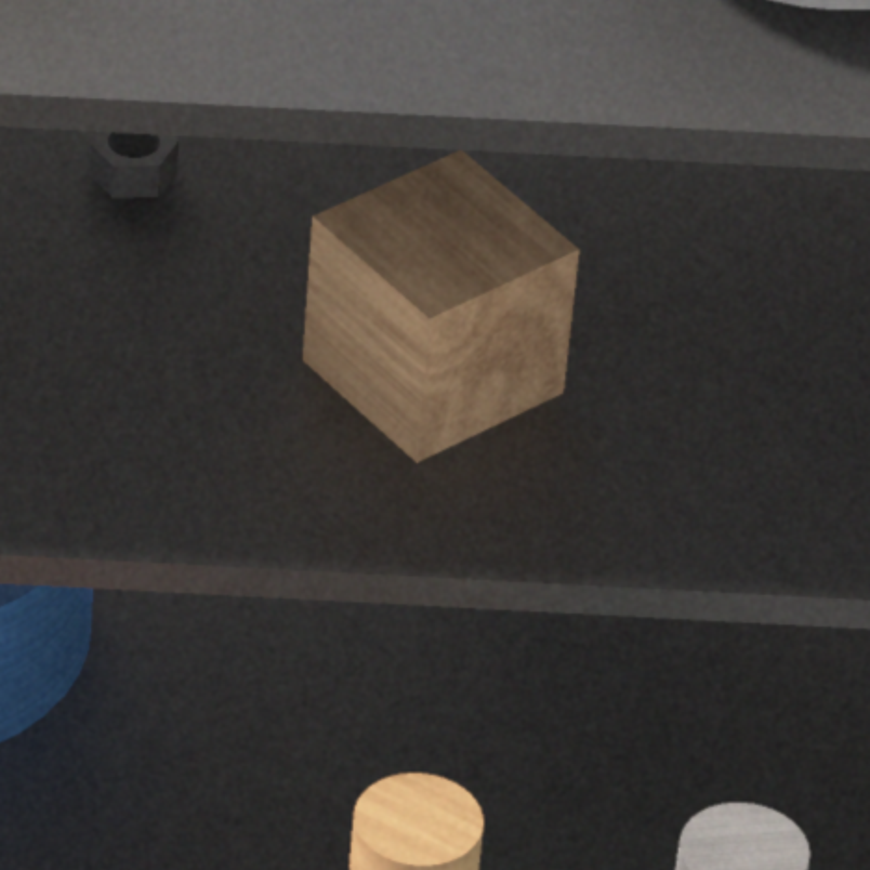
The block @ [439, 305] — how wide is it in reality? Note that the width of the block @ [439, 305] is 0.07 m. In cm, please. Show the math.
True size ≈ 7.0 cm (from the question)
There's nothing to calculate: the width is 7.0 cm.
